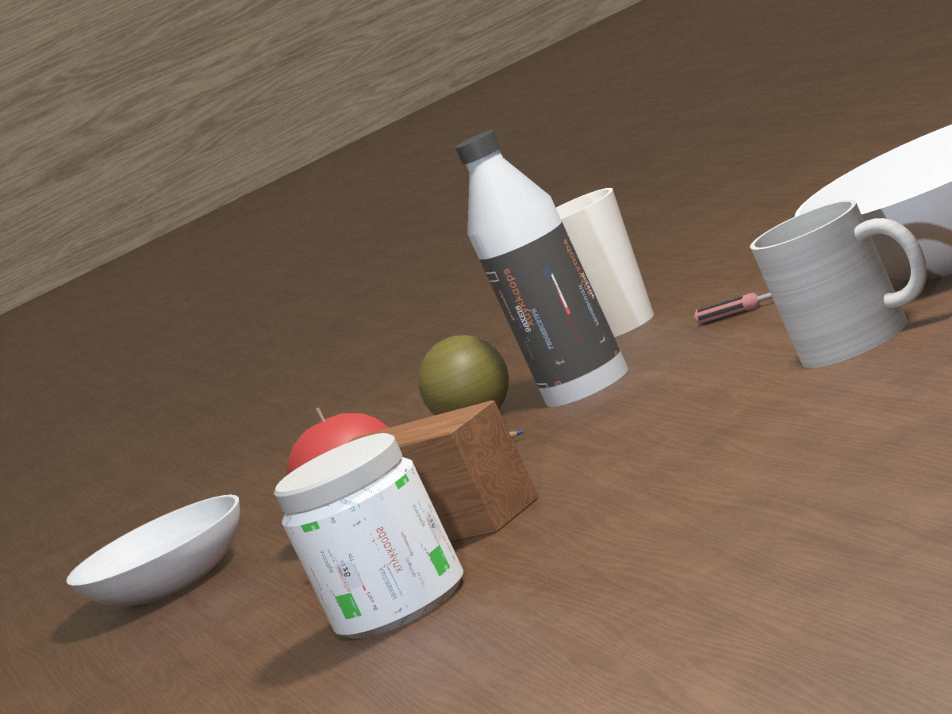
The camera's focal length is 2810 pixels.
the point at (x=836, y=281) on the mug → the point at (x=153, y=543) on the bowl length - 2 ft
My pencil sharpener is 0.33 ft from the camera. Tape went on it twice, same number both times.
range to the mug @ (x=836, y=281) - 6 ft
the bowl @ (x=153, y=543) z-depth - 7 ft
